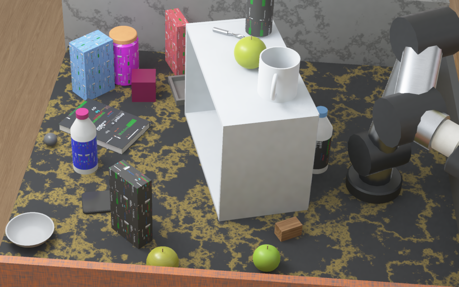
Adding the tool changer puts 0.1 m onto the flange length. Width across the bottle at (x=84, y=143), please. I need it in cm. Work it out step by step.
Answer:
Distance from the camera ≈ 239.6 cm
Opposite edges: (71, 142), (96, 140)
Size in the image = √((96 − 71)² + (142 − 140)²) = 25 px
Focal length ≈ 1000 px
Physical size = distance from the camera × size in the image ÷ focal length = 239.6 × 25 ÷ 1000 = 6.0 cm
